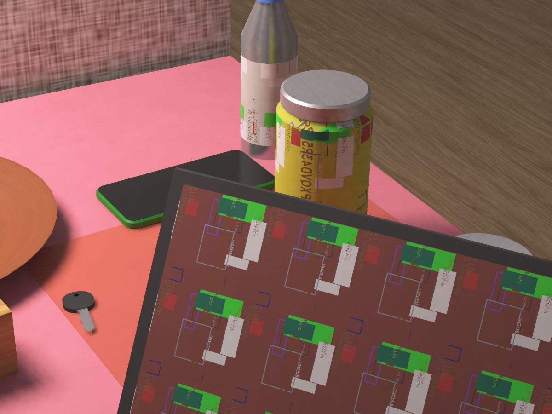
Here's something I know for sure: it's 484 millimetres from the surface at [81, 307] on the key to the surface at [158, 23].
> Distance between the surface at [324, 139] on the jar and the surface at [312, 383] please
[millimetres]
261 millimetres
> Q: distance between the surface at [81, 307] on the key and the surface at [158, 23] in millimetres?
484 millimetres
